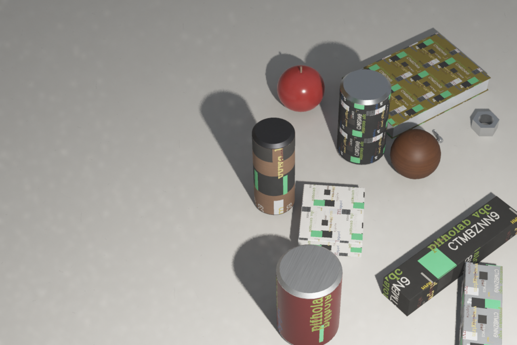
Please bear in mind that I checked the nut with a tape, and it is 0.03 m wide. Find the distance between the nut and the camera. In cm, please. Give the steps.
Physical size: about 3.0 cm (your figure)
Opposite edges: (471, 123), (498, 123)
Size in the image = 498 - 471 = 27 px
Focal length: about 1000 px
Distance = focal length * physical size / size in the image = 1000 * 3.0 / 27 = 111.1 cm
